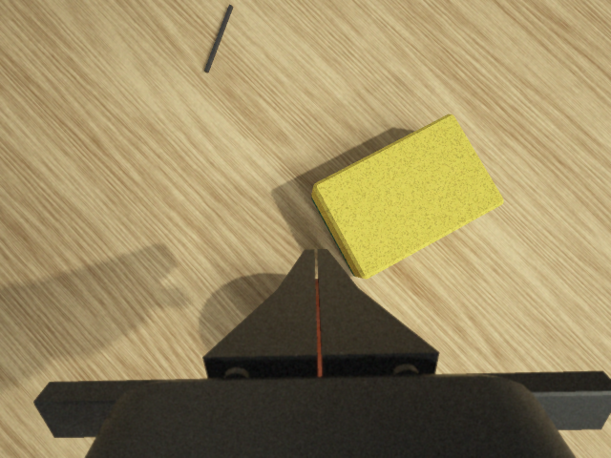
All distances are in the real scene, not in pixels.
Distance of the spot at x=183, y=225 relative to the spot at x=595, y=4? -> ~0.34 meters.
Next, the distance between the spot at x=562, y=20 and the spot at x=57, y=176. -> ~0.375 meters.
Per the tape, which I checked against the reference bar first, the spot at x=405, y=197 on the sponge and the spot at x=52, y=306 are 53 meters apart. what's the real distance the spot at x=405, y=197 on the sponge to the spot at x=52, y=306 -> 53 meters can't be right. It looks like about 0.232 meters.
